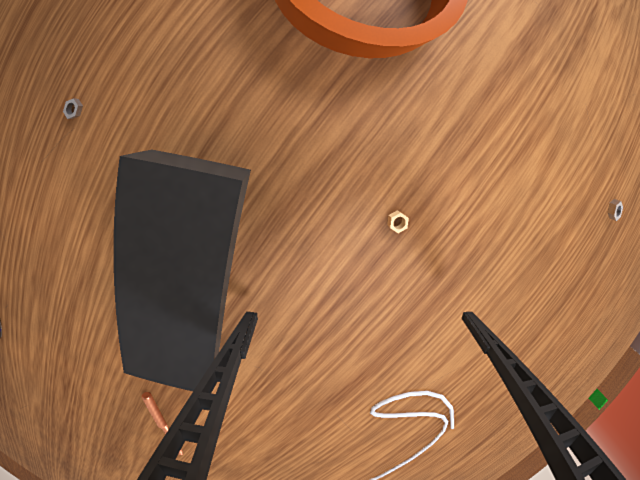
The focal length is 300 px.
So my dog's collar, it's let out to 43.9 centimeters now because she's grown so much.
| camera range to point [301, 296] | 16.5 centimeters |
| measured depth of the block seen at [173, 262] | 11.5 centimeters |
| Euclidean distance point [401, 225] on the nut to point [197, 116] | 11.6 centimeters |
